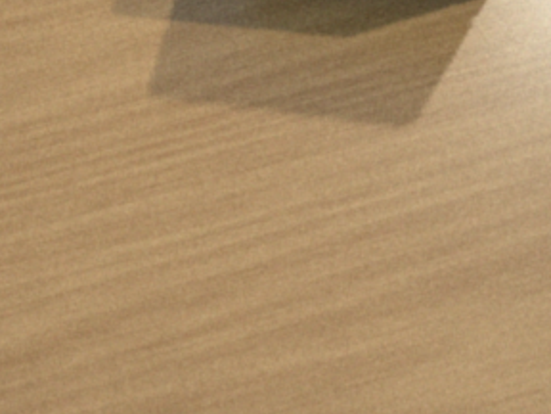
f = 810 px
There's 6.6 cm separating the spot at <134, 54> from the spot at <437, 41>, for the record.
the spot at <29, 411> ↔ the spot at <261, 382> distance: 4 cm
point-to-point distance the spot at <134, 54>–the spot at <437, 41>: 6.6 cm
